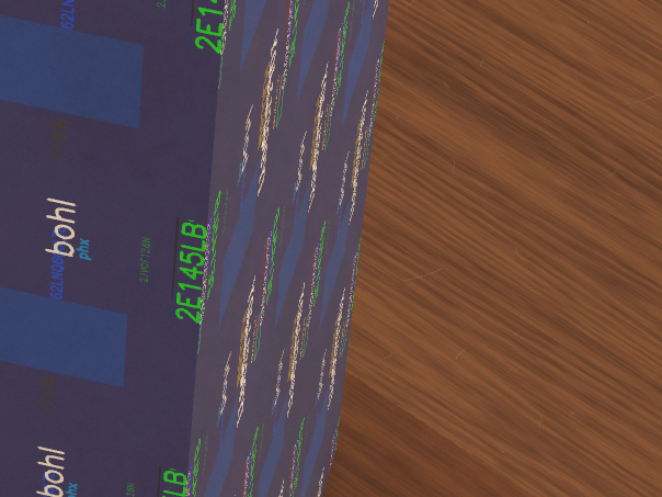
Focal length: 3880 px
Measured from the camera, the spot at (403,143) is 2.226 m away.
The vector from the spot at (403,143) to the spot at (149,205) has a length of 1.613 m.
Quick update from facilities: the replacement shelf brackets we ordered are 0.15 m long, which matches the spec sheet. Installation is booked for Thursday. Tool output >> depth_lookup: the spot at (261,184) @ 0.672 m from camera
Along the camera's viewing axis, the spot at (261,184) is 0.672 m out.
